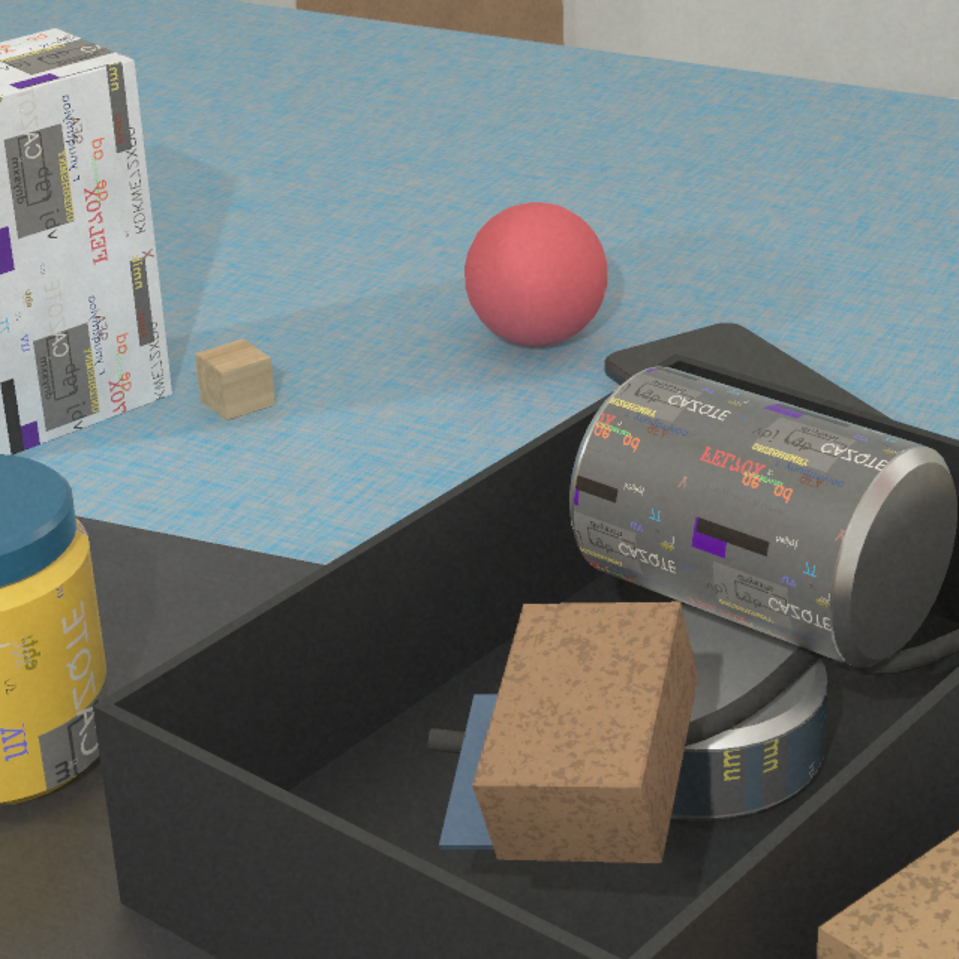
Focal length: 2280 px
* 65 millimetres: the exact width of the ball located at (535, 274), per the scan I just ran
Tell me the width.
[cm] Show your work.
Actual size = 6.5 cm (given)
No estimate is needed, so the answer is 6.5 cm.
